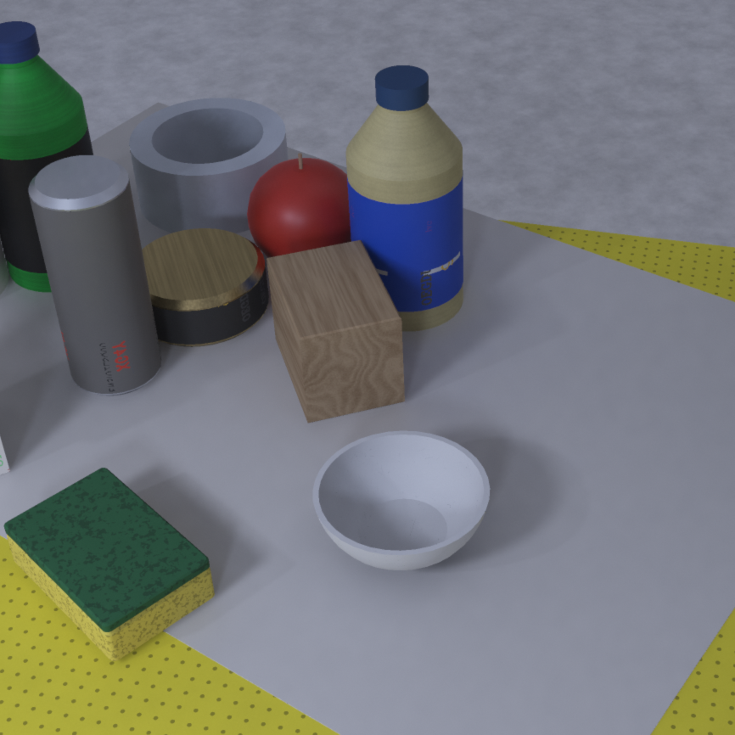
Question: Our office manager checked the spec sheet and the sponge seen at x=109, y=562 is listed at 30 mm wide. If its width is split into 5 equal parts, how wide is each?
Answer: 6 mm

